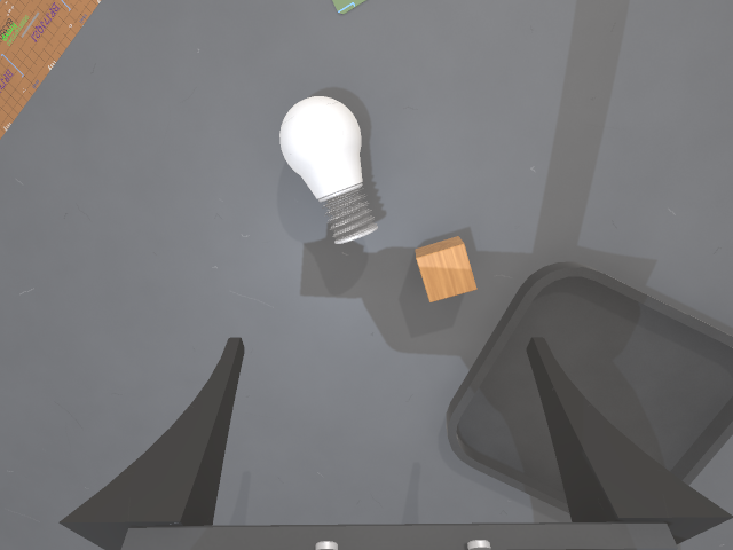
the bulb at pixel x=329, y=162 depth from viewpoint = 20.3 centimetres.
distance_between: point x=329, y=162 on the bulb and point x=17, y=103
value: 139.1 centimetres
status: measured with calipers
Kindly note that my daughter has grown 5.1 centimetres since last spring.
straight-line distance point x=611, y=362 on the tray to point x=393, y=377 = 13.1 centimetres.
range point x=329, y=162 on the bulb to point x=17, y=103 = 139.1 centimetres.
